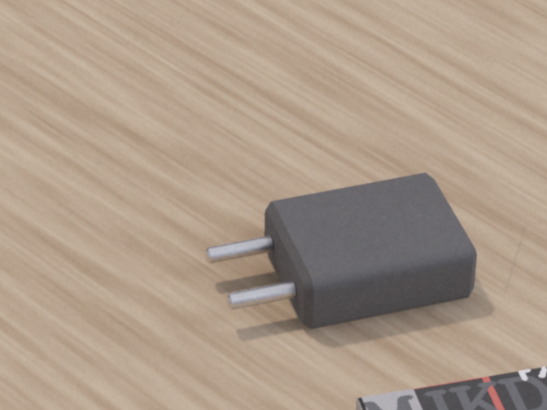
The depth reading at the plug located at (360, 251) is 63.7 centimetres.
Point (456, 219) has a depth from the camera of 65 centimetres.
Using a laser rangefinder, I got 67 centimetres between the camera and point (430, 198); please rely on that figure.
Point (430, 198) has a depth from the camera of 67 centimetres.
